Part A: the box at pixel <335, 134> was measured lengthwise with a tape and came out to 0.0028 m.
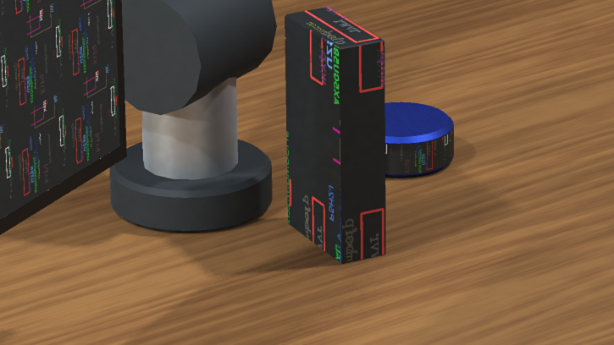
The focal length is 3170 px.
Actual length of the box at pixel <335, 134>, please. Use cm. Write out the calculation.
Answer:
0.0028 m can't be right, so I'll go by the picture.
Distance: about 234.5 cm
Edges: (334, 10), (338, 260)
Apparent size = sqrt((338 - 334)^2 + (260 - 10)^2) = 250 px
True size = distance * apparent size / focal length = 234.5 * 250 / 3170 = 18.5 cm
